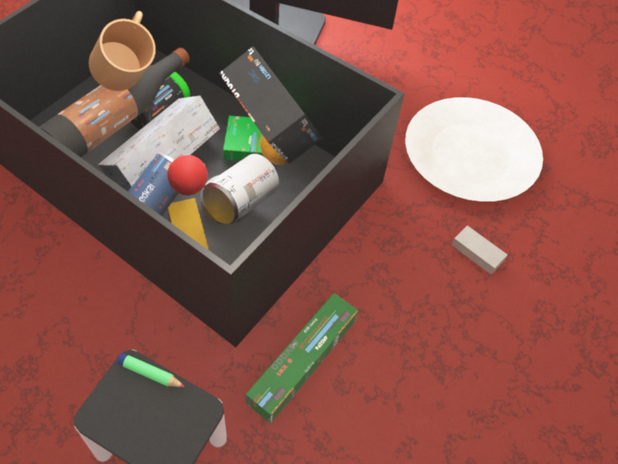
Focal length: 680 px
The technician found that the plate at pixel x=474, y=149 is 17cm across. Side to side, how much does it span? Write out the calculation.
Actual size ≈ 17.0 cm (from the question)
So the width is 17.0 cm.
